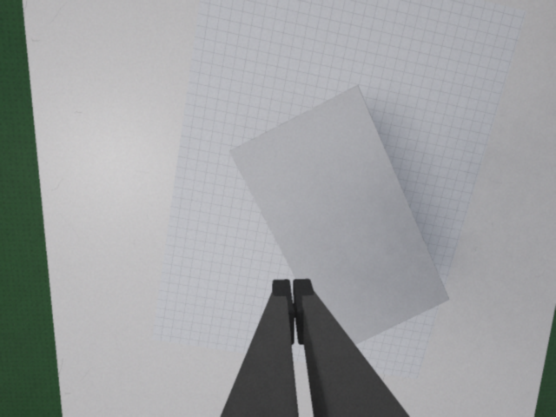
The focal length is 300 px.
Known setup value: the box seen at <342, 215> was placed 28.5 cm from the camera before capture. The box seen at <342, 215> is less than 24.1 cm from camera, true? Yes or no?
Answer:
No
